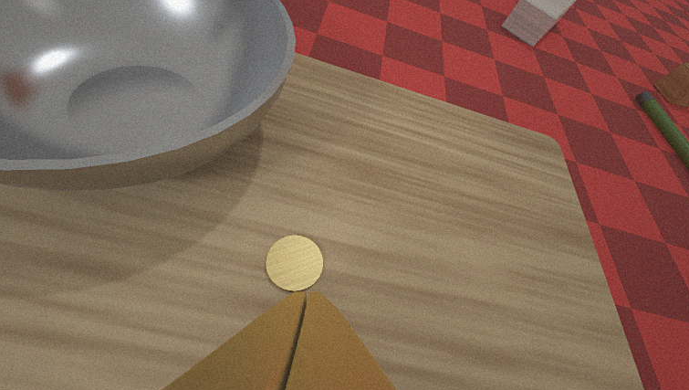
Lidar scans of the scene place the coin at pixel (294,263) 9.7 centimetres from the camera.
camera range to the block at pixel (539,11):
22.3 centimetres
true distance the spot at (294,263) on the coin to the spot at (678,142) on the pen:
28.2 centimetres
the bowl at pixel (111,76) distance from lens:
11.5 centimetres
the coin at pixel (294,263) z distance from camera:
9.7 centimetres
